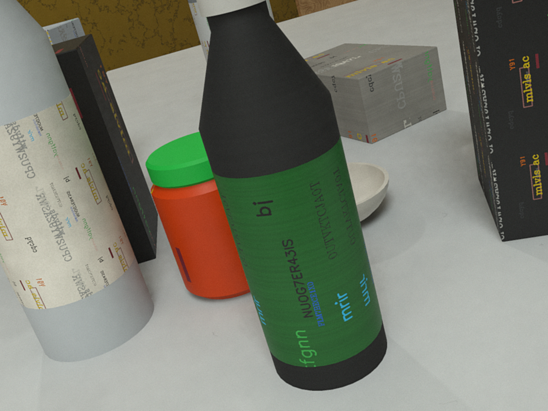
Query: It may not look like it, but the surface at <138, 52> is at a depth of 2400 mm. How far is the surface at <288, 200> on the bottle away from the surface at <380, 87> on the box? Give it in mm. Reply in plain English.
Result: Measured in 3D, the distance from the surface at <288, 200> on the bottle to the surface at <380, 87> on the box is 277 mm.
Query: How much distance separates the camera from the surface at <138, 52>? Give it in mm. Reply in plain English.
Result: The surface at <138, 52> is at a depth of 2400 mm.
